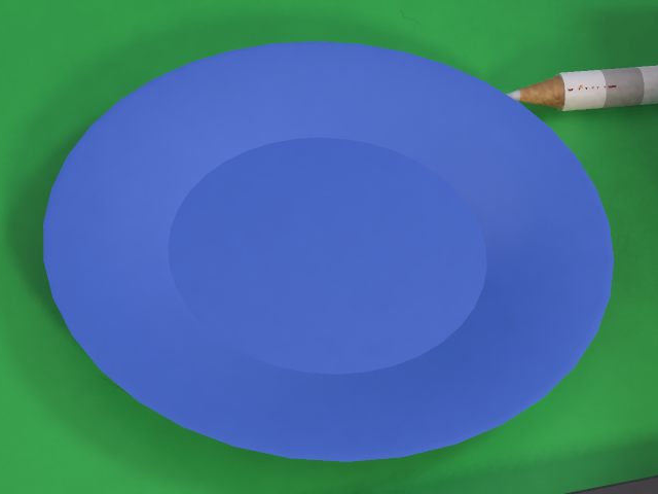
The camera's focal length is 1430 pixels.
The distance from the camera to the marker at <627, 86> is 61.2 centimetres.
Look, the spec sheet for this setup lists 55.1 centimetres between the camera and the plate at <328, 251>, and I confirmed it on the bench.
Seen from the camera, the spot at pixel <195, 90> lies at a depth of 59.4 centimetres.
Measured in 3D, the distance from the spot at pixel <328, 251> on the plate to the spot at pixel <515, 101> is 10.9 centimetres.
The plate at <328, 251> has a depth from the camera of 55.1 centimetres.
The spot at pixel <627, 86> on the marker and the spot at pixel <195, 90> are 18.4 centimetres apart.
